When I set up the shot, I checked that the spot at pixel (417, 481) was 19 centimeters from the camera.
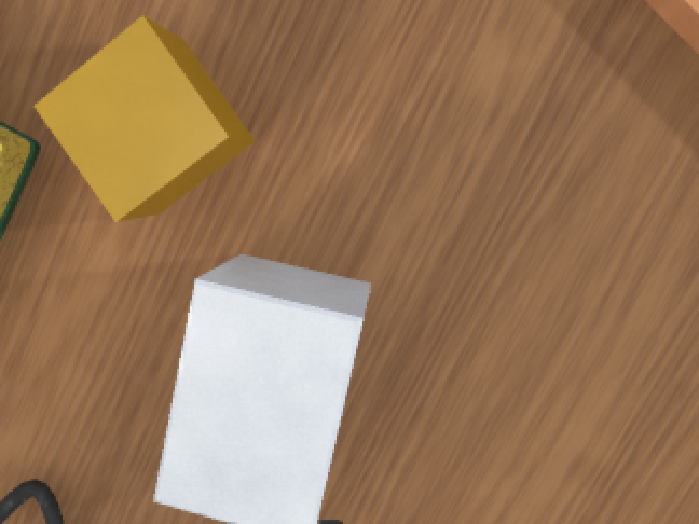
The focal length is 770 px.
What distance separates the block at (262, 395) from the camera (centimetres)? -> 14.3 cm
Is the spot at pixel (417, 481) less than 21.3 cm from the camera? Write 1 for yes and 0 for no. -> 1
